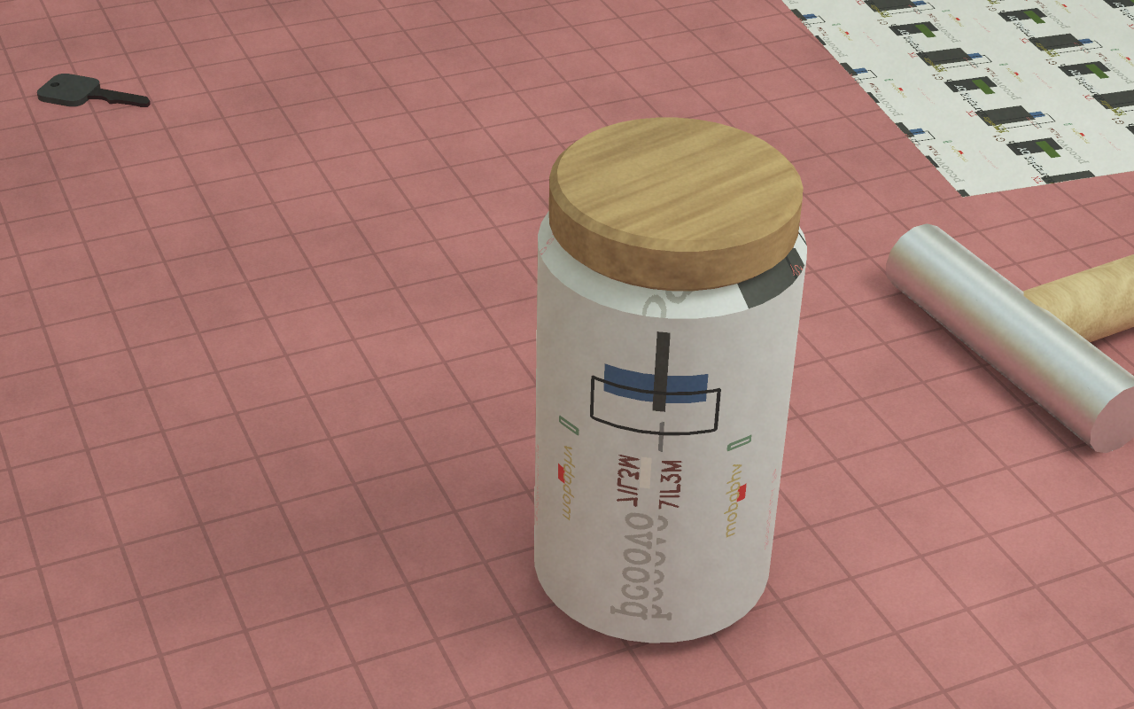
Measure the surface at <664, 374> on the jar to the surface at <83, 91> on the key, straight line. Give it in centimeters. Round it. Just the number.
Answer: 41
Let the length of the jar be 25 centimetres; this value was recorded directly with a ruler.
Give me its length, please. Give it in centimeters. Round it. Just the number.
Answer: 25
